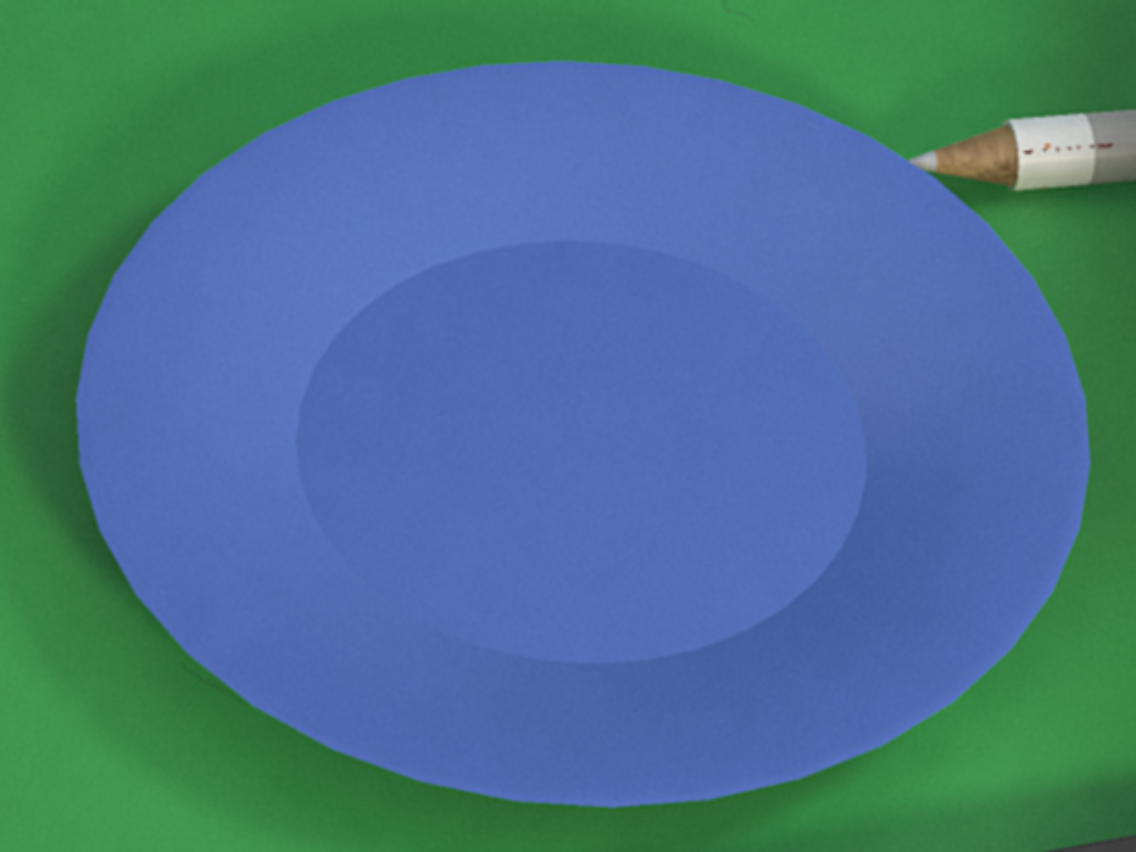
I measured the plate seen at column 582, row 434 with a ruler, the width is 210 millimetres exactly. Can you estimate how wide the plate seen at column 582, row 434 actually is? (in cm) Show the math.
True span ~ 21.0 cm, as given
So the width is 21.0 cm.
